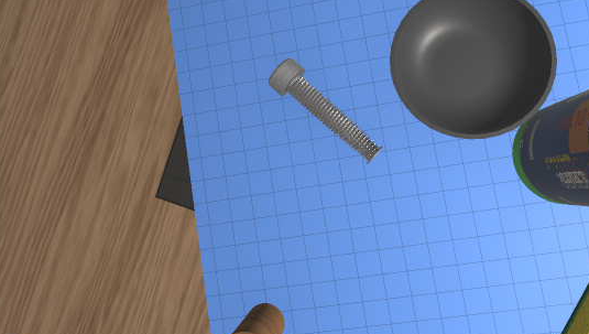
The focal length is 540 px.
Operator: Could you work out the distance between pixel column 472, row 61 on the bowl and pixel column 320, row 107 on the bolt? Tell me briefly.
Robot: 108 mm or so.
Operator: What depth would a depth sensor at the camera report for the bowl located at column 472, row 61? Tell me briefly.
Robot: Roughly 372 mm.
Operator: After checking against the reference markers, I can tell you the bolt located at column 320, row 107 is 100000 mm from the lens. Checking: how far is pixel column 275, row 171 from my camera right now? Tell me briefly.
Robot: Depth: 386 mm.
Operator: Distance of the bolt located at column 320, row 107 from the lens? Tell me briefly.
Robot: That 100000 mm doesn't fit this picture. I'd estimate 366 mm.
